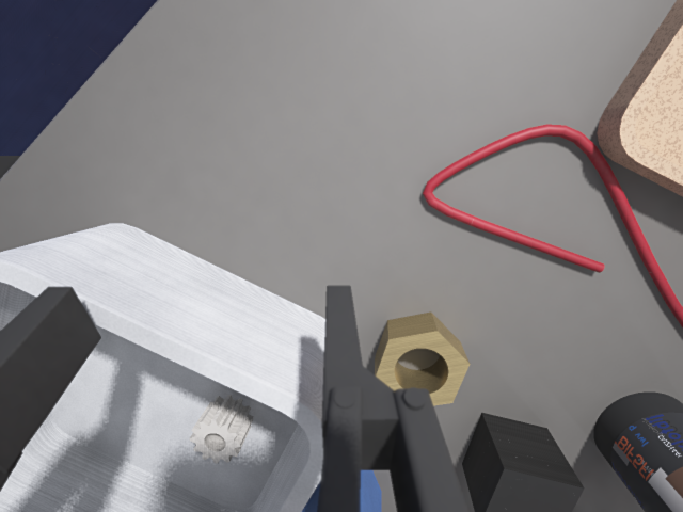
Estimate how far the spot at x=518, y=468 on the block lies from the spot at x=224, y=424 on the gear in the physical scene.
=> around 14 cm
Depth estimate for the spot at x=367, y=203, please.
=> around 16.8 cm
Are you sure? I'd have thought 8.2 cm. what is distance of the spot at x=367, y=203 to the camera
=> around 16.8 cm
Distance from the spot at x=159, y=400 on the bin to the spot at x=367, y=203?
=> around 16.5 cm
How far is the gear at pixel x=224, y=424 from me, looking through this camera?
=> around 18.3 cm
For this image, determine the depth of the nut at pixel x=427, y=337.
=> around 16.2 cm
